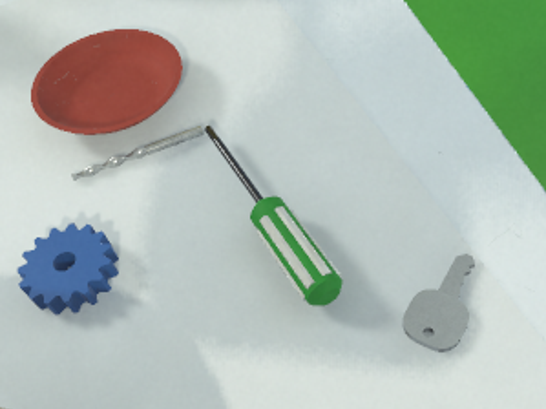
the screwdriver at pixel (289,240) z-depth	0.237 metres
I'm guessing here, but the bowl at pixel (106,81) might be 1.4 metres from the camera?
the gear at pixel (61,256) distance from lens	0.256 metres
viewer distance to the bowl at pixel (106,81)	0.326 metres
